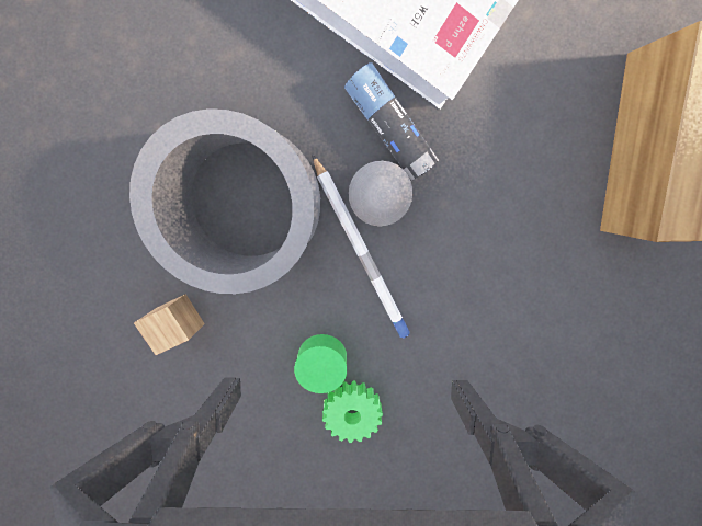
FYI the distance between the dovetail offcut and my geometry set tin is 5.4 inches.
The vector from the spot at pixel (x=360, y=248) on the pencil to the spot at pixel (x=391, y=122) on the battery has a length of 3.2 inches.
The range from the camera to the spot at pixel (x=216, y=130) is 6.9 inches.
